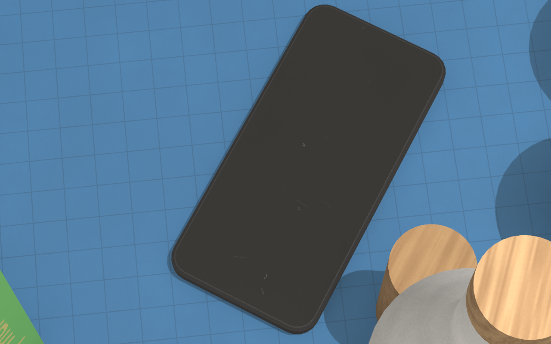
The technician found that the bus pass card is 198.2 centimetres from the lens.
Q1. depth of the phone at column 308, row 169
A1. 75 centimetres

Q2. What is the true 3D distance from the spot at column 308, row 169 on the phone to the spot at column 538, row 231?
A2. 11.5 centimetres

